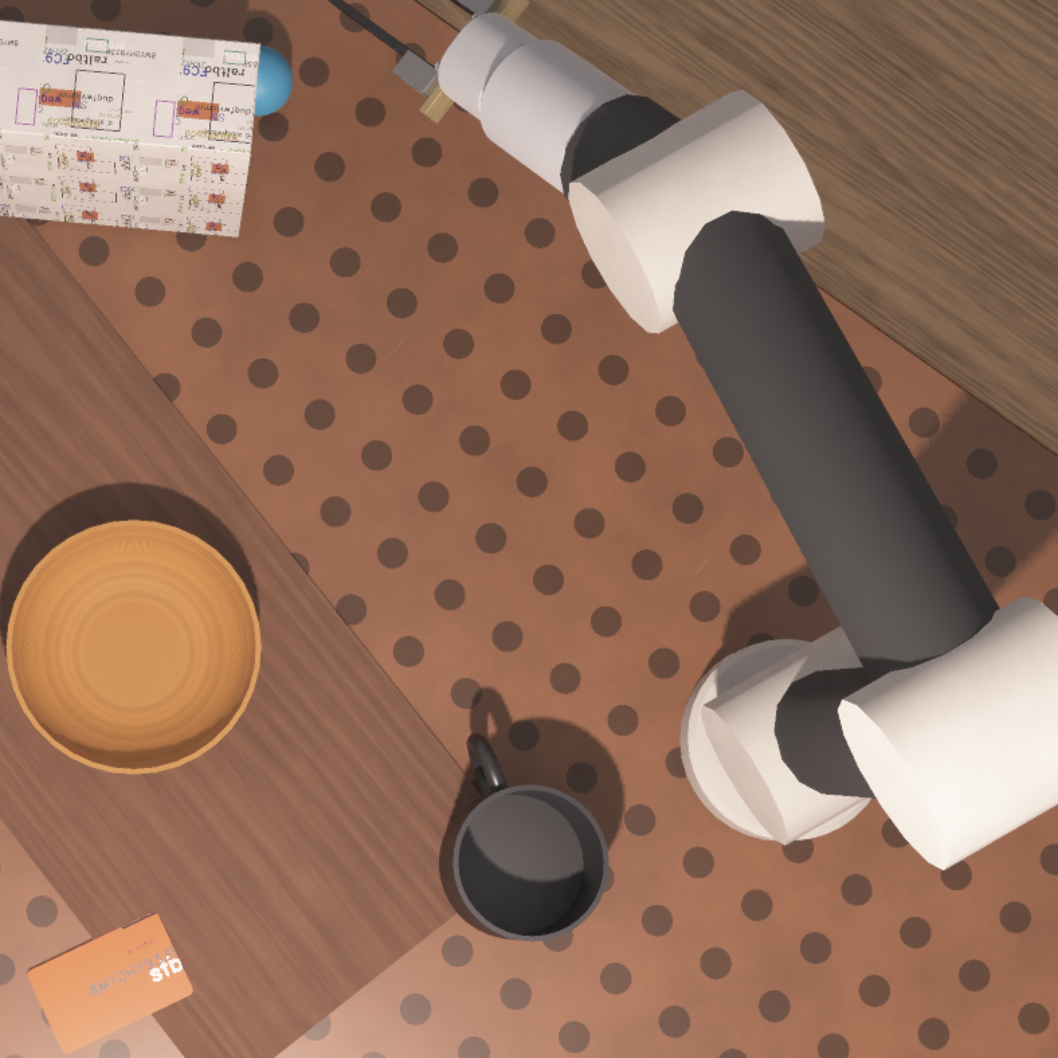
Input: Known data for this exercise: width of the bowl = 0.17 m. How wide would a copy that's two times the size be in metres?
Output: 0.34 m.
